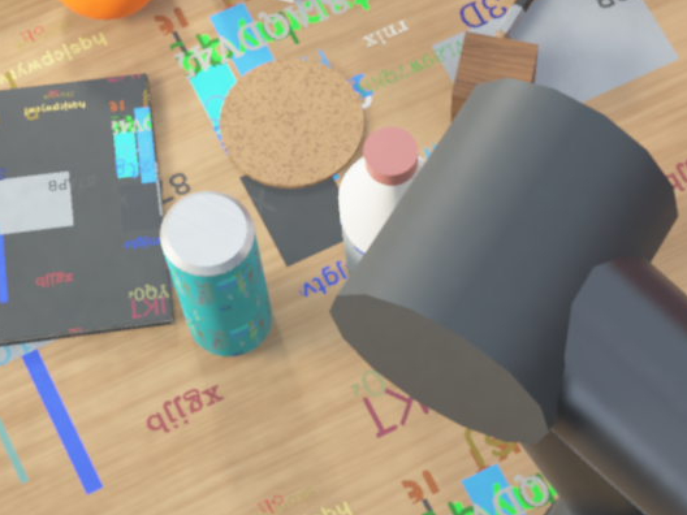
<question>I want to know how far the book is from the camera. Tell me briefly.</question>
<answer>47.2 inches from the camera.</answer>
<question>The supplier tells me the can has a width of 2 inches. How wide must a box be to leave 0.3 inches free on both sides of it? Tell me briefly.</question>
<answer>That would be 2.6 inches.</answer>
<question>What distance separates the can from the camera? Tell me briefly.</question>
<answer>The camera is 40.8 inches from the can.</answer>
